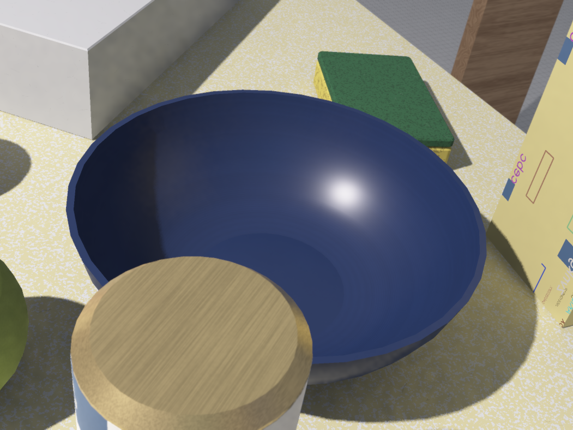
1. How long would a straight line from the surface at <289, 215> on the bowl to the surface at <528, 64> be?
Estimated: 1.457 m.
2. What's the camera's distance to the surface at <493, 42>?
I'd estimate 1.573 m.
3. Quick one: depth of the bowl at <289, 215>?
Roughly 0.392 m.
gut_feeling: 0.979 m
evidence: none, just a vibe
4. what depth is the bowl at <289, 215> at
The bowl at <289, 215> sits about 0.392 m away.
